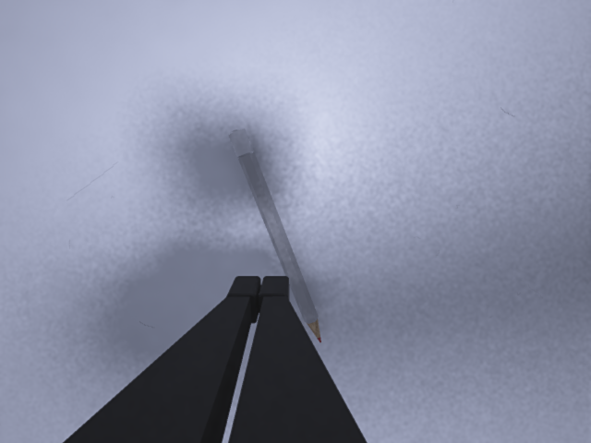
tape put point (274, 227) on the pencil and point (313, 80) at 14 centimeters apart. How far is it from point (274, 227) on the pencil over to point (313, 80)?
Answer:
14 centimeters.
